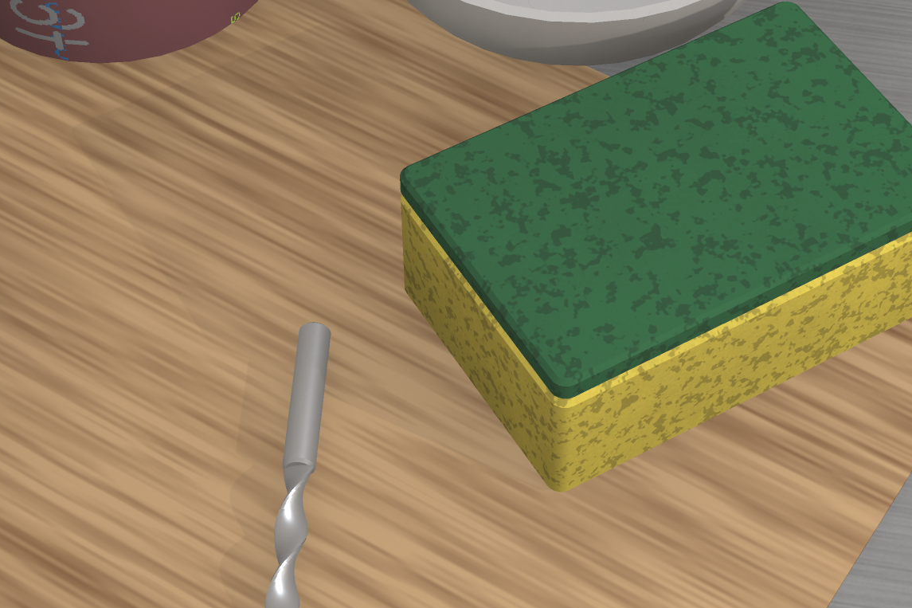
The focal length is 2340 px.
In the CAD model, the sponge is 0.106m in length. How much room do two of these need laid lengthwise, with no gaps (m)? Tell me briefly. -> It works out to 0.212m.
